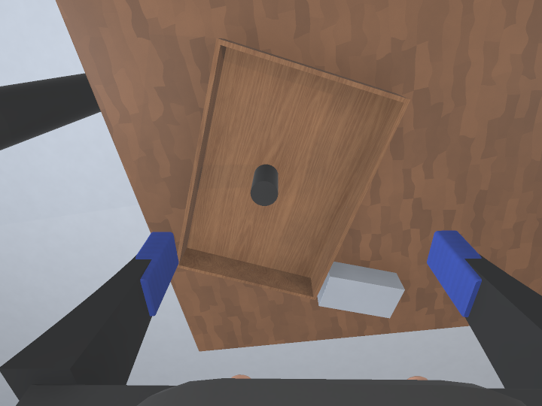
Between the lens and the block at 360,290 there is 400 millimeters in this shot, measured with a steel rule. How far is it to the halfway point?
200 millimeters.
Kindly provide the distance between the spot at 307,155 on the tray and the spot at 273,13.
Roughly 142 millimeters.
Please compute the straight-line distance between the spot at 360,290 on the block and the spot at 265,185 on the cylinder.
Roughly 196 millimeters.
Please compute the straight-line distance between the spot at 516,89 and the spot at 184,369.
Roughly 1986 millimeters.
